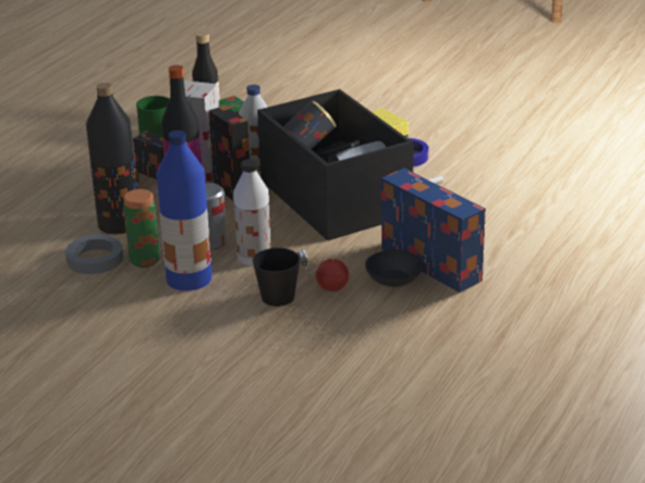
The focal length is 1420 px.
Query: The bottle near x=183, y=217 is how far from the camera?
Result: The camera sees the bottle near x=183, y=217 at a depth of 2.61 m.
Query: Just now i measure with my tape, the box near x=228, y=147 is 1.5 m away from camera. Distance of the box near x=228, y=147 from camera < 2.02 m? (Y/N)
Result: Y.
